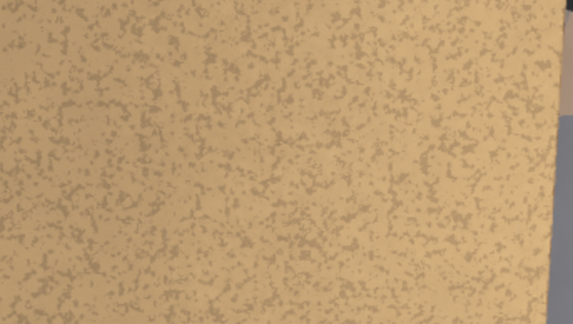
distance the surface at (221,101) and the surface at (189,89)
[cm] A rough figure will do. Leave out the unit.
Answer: 1
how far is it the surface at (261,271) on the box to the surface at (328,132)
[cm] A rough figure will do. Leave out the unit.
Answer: 4
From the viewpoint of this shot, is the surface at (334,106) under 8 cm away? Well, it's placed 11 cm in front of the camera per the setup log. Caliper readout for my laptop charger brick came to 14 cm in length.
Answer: no
